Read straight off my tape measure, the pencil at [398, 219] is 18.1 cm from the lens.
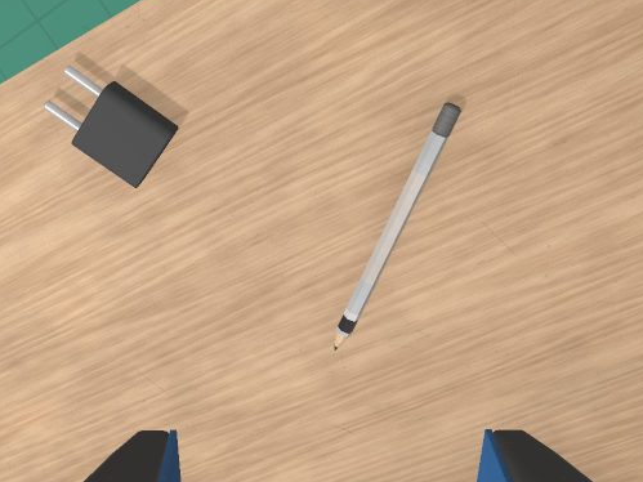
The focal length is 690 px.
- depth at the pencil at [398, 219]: 18.1 cm
